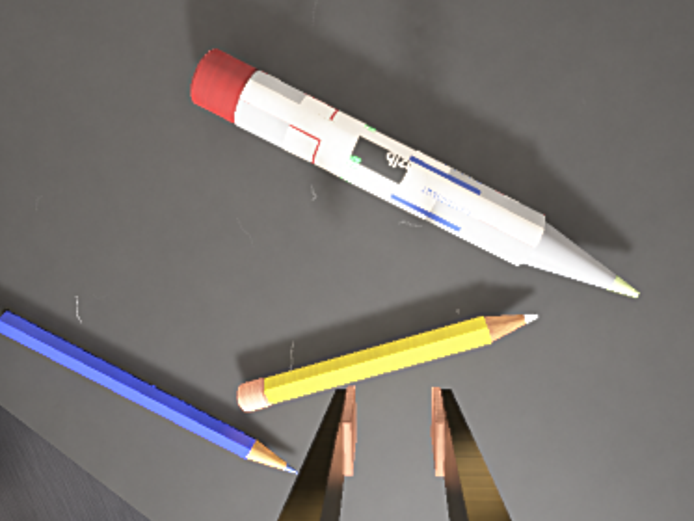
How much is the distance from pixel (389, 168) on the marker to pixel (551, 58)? about 5.9 centimetres
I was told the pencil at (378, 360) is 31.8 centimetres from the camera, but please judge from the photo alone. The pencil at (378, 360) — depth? about 18.2 centimetres
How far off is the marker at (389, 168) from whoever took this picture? about 15.7 centimetres
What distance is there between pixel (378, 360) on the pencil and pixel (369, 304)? about 1.9 centimetres
